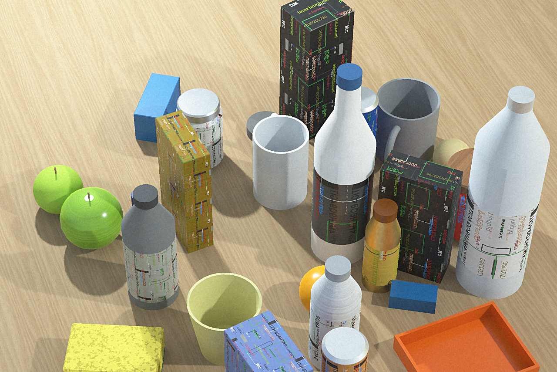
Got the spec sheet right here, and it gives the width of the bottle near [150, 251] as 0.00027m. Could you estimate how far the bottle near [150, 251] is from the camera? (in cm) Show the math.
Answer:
0.00027m can't be right, so I'll go by the picture.
Actual size ≈ 6.4 cm
Endpoints: (123, 249), (176, 244)
Size in pixels = √((176 − 123)² + (249 − 244)²) = 53 px
Focal length ≈ 1360 px
Depth = focal length × actual size ÷ size in pixels = 1360 × 6.4 ÷ 53 = 164.2 cm
